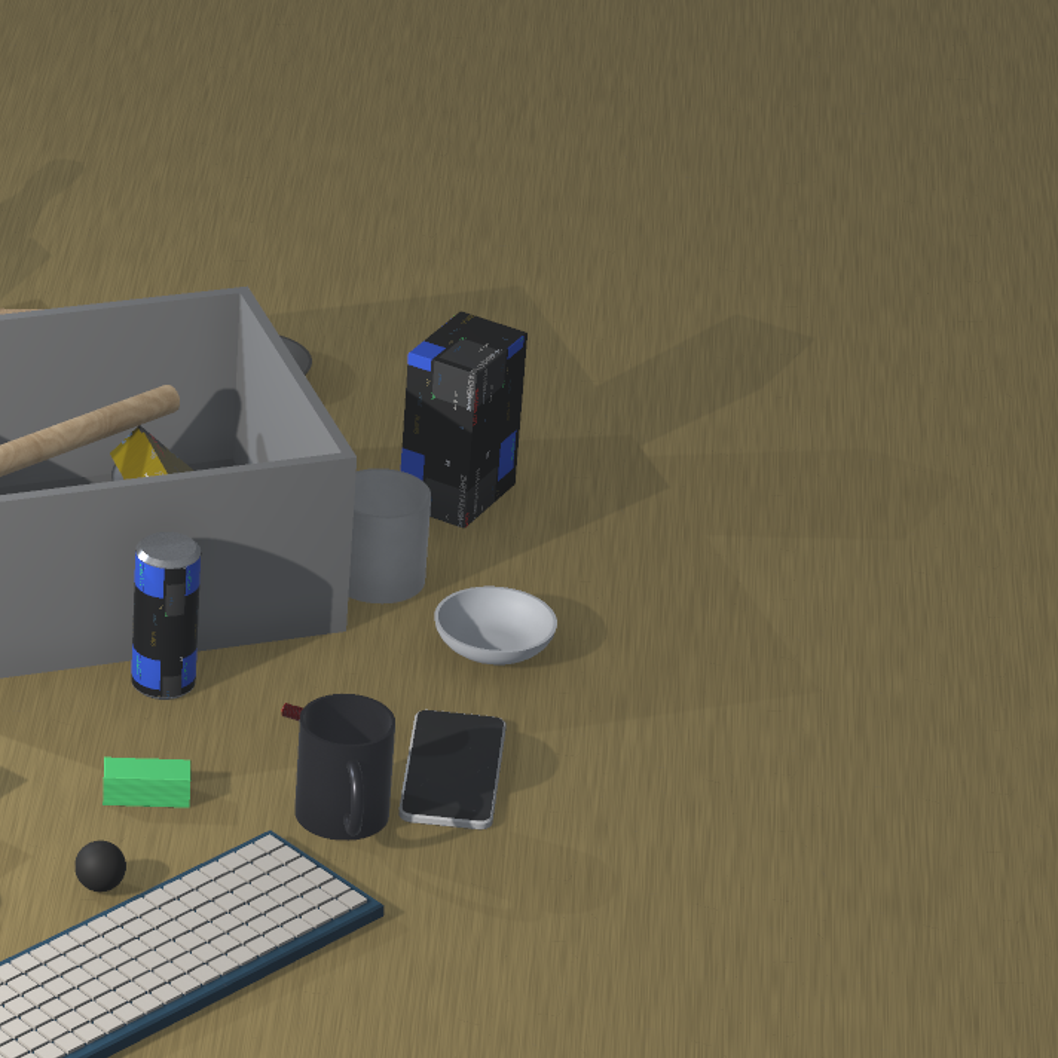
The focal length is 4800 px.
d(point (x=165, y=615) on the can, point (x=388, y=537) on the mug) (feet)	0.8
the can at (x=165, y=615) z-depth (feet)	12.8
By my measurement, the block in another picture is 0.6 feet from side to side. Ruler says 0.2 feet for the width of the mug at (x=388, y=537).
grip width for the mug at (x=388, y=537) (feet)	0.2
